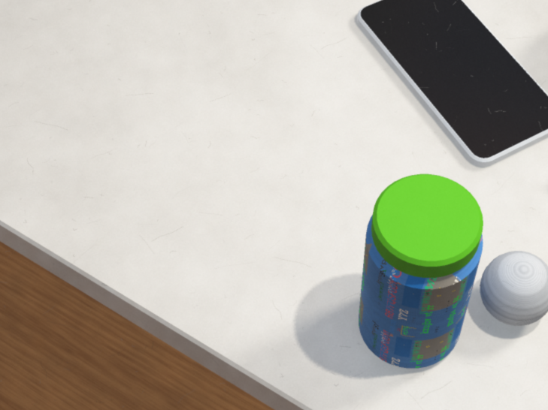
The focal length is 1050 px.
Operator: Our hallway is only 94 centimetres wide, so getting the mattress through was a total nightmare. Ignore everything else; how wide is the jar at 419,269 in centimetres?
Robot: 5.7 centimetres
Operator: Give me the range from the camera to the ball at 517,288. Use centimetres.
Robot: 58.9 centimetres
